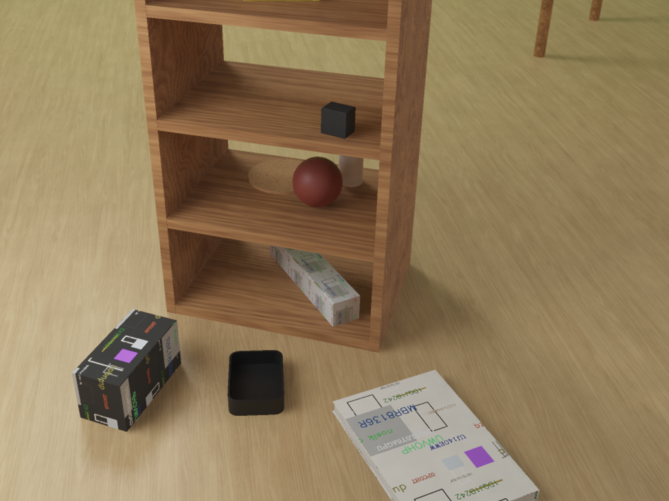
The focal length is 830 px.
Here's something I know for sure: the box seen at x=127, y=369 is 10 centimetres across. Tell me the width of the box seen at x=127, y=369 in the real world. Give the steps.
True size = 10.0 cm, as given
So the width is 10.0 cm.
